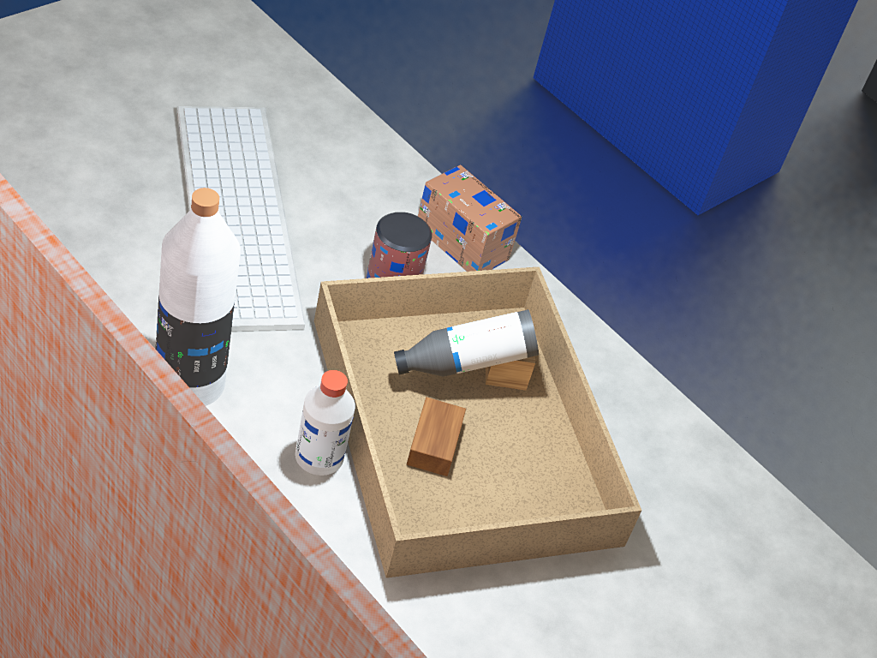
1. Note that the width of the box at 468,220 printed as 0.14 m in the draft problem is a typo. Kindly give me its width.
0.11 m
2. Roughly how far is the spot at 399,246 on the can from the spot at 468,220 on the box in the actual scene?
0.14 m
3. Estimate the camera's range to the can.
1.92 m
